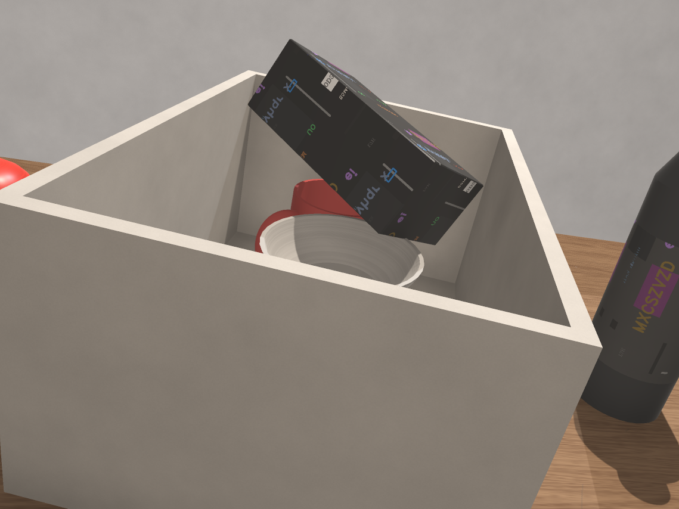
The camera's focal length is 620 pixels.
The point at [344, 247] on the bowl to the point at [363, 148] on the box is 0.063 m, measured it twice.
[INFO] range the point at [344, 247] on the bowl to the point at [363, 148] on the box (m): 0.063
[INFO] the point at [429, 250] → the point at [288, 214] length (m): 0.137
